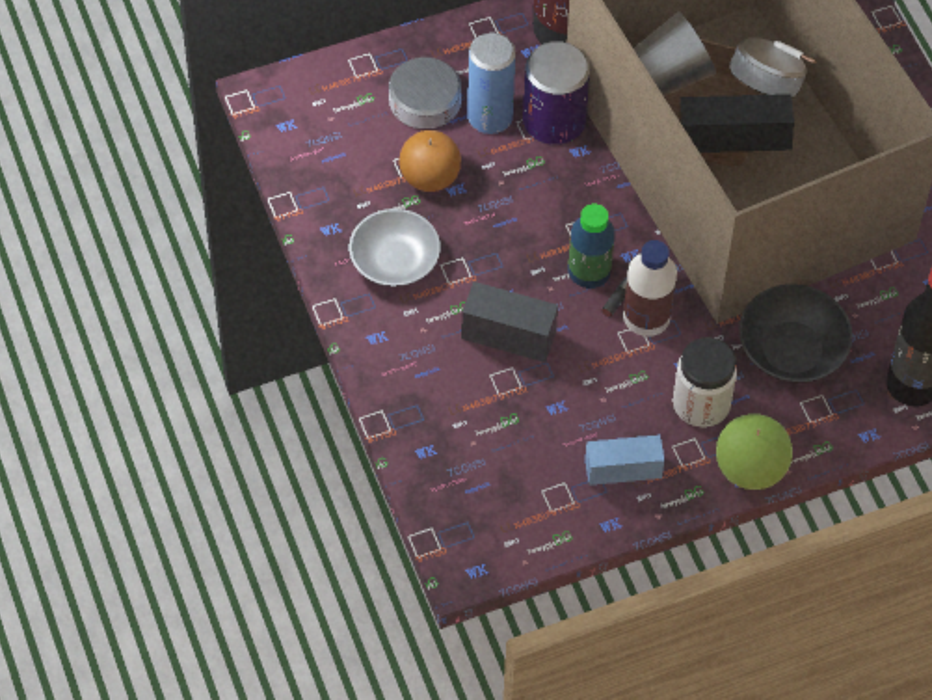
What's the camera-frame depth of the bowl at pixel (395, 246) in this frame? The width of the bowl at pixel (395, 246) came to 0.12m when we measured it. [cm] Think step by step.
Real size: about 12.0 cm, as given
Edges: (365, 276), (423, 218)
Size in the image = sqrt((423 - 365)^2 + (276 - 218)^2) = 82 px
Focal length: about 2830 px
Distance from the camera = focal length * real size / size in the image = 2830 * 12.0 / 82 = 414.1 cm
